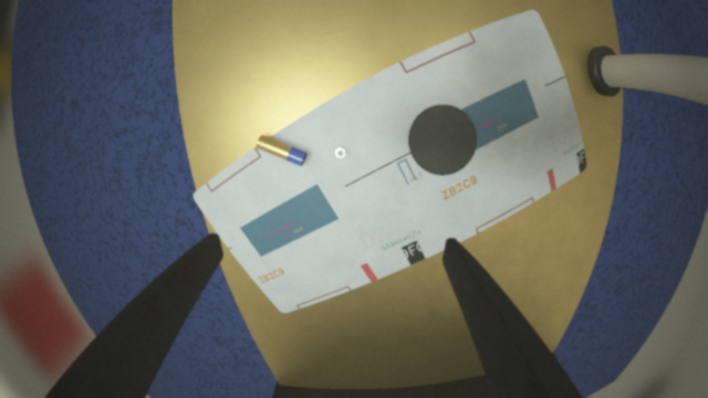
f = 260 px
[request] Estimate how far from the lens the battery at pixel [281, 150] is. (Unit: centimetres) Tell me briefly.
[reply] Its depth is about 33.9 centimeters.
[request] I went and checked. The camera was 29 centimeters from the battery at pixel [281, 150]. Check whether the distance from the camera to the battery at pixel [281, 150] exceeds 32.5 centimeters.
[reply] No
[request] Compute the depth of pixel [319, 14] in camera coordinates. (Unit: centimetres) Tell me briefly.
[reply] It's 24.9 centimeters away.
